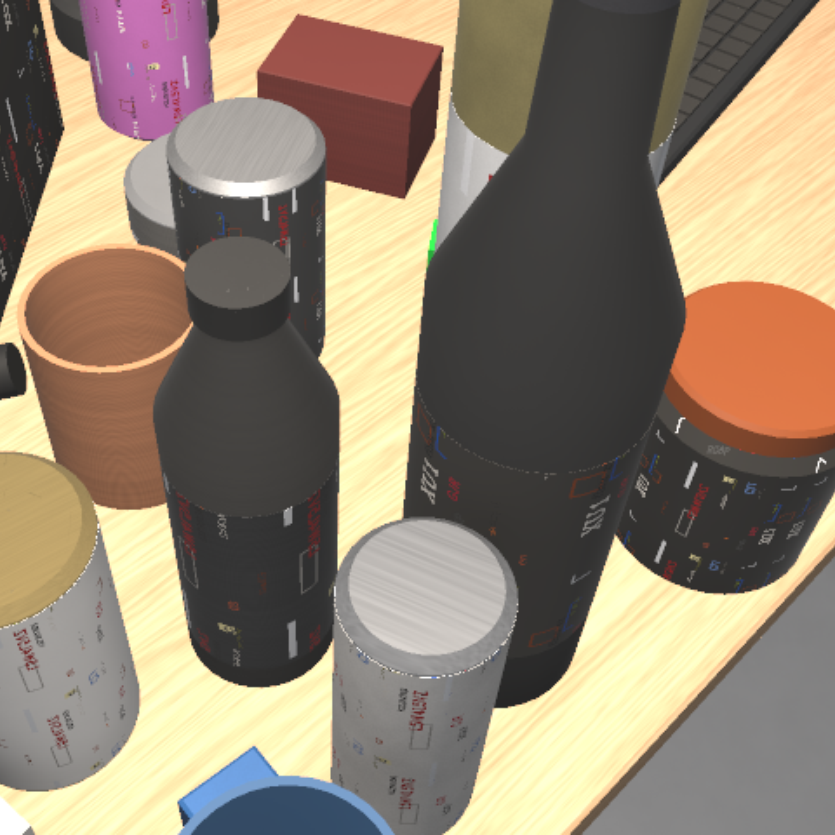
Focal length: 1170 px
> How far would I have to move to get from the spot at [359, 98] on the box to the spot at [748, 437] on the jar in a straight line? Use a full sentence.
The distance from the spot at [359, 98] on the box to the spot at [748, 437] on the jar is 29.8 centimeters.
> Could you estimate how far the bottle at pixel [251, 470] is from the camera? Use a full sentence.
The distance from the camera to the bottle at pixel [251, 470] is 35.4 centimeters.
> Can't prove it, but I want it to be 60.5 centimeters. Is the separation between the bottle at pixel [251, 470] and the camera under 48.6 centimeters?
Yes.
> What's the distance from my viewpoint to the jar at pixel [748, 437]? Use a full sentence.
The jar at pixel [748, 437] has a depth from the camera of 41.9 centimeters.
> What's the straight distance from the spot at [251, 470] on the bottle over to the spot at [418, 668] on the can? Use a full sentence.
The Euclidean distance from the spot at [251, 470] on the bottle to the spot at [418, 668] on the can measures 8 centimeters.
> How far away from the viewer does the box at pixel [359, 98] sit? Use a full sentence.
Measured from the camera, the box at pixel [359, 98] is 61.3 centimeters away.
